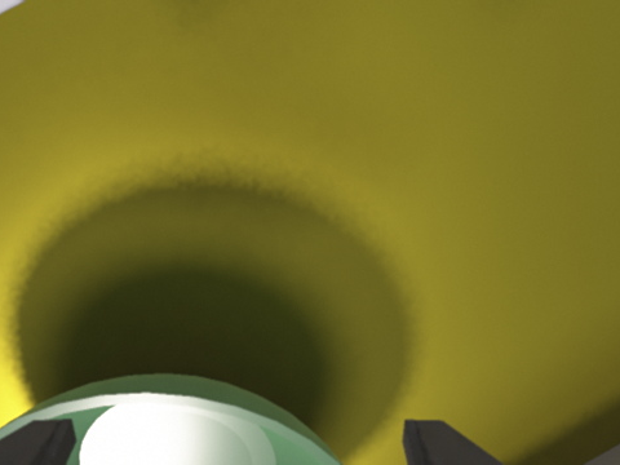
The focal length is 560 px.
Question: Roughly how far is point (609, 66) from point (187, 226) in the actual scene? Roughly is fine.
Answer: 5 inches

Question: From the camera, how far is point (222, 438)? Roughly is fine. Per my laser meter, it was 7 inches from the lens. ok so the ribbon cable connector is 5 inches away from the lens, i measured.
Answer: 7 inches

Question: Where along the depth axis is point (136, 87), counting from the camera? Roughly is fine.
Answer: 5 inches

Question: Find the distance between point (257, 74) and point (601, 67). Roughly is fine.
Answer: 3 inches

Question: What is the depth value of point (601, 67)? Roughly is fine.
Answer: 5 inches

